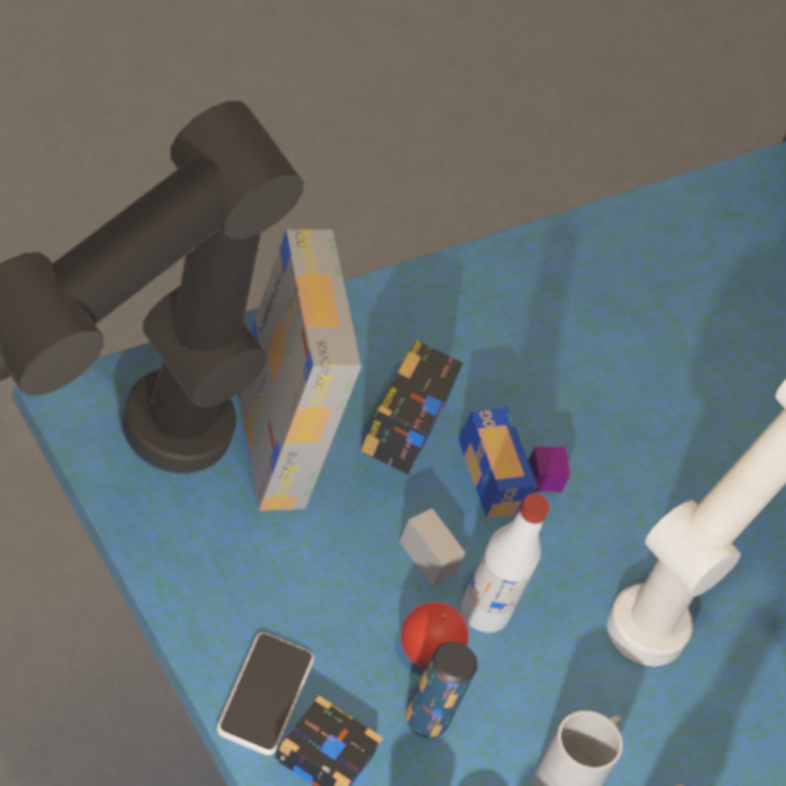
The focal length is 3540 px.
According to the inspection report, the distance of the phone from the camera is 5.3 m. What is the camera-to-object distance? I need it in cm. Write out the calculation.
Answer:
Depth ≈ 530.0 cm, as given
Answer: 530.0 cm
